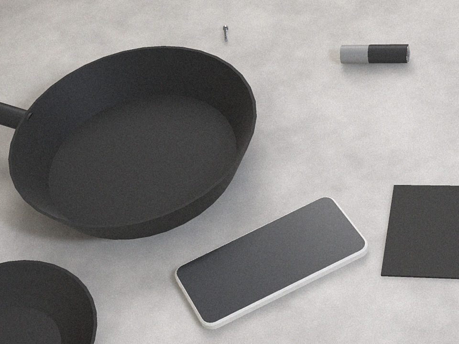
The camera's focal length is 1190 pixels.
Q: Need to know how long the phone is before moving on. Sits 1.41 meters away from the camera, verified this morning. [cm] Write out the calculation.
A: Distance = 141.0 cm (given)
Edges: (189, 301), (351, 221)
Size in the image = √((351 - 189)² + (301 - 221)²) = 181 px
Physical size = distance × size in the image / focal length = 141.0 × 181 / 1190 = 21.4 cm
